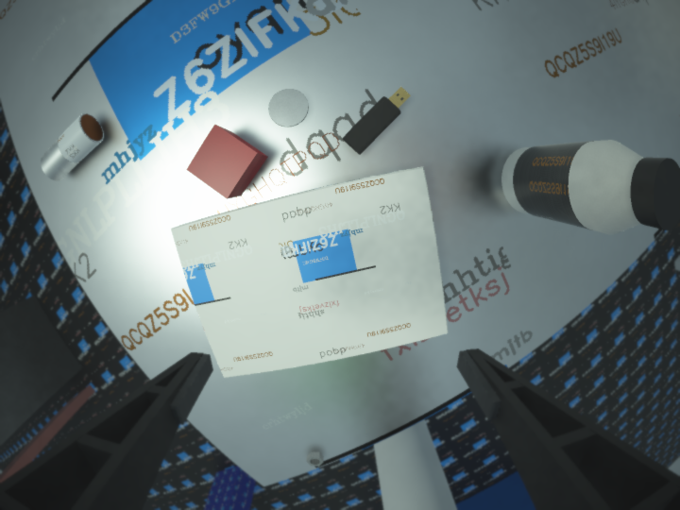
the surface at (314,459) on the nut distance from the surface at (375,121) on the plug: 270mm
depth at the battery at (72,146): 156mm
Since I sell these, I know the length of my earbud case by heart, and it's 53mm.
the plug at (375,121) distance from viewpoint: 174mm
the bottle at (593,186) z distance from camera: 110mm
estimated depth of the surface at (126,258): 199mm
